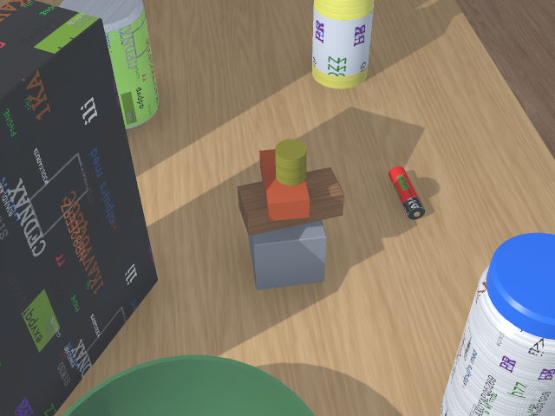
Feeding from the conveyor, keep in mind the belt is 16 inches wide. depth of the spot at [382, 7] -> It's 31.4 inches away.
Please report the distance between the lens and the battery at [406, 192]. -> Its depth is about 22.4 inches.
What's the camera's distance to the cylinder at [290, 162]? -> Somewhere near 17.7 inches.
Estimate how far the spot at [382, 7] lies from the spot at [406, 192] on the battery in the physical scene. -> About 12.4 inches, straight-line.
